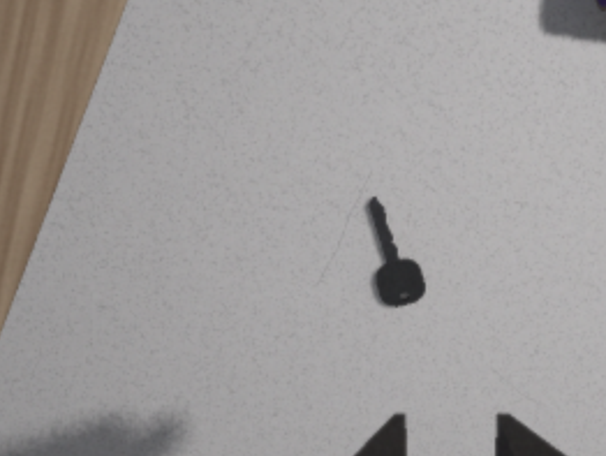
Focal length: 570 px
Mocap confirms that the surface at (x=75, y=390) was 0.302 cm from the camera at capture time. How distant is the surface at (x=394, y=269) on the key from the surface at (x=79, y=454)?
0.192 meters

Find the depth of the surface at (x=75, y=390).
It looks closer to 0.302 meters, so I'd double-check that 0.302 cm.

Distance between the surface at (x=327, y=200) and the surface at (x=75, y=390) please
0.159 meters

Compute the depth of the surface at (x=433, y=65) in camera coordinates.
0.244 meters

